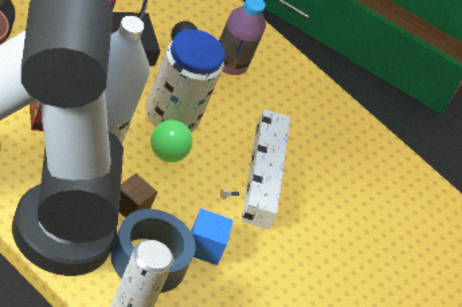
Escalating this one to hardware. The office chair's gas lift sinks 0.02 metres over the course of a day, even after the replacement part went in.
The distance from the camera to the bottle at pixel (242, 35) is 3.02 metres.
